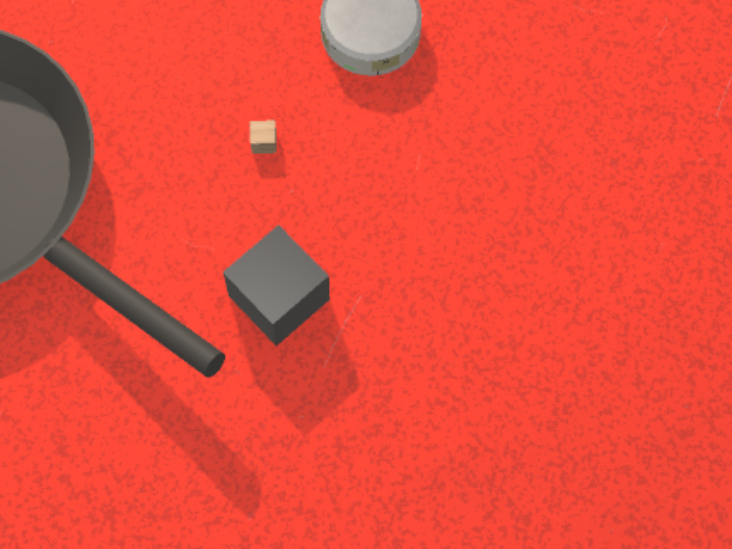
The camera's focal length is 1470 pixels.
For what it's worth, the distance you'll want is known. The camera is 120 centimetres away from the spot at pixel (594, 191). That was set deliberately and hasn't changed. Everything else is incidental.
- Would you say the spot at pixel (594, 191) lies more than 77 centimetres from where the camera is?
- yes
